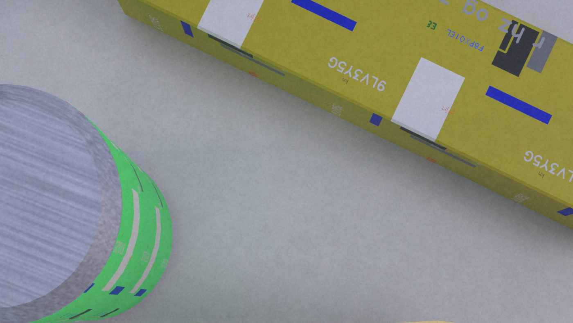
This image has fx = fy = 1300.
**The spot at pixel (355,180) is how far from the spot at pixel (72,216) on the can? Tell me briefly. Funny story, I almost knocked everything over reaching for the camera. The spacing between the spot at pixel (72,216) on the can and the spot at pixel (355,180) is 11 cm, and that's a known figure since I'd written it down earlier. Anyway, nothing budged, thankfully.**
The answer is 11 cm.

